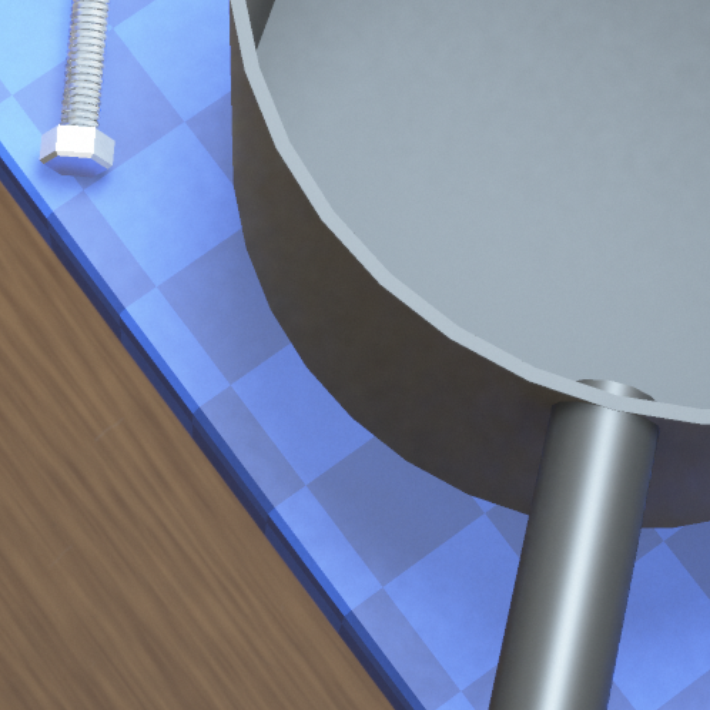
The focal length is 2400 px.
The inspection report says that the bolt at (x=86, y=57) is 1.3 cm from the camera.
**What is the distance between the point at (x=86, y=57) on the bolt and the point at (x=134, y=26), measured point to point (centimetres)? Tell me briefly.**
That's roughly 2.1 cm.

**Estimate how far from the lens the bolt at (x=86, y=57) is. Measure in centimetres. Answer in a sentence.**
It looks closer to 59.2 cm, so I'd double-check that 1.3 cm.

